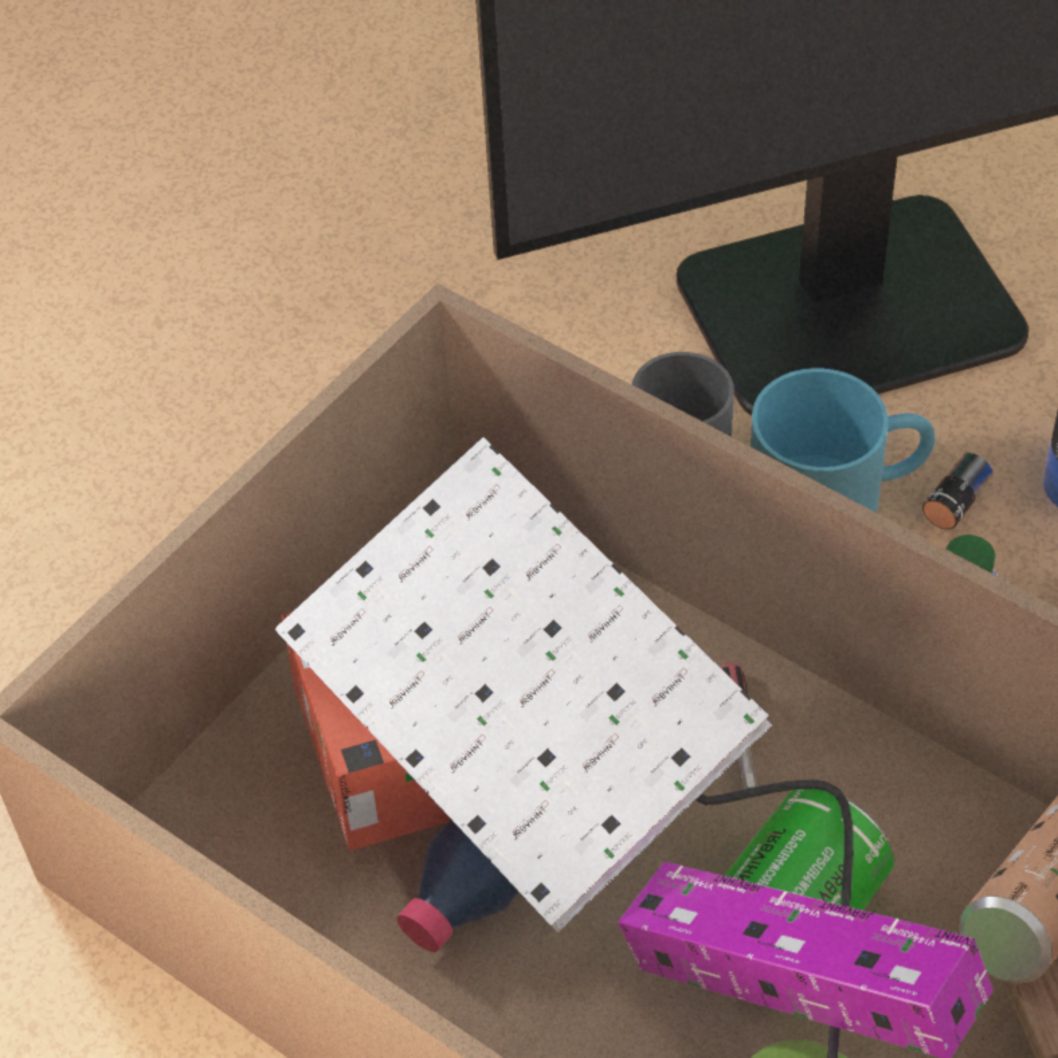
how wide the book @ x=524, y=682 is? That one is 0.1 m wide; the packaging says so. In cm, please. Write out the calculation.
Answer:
Actual size = 10.0 cm (from the question)
No estimate is needed, so the answer is 10.0 cm.
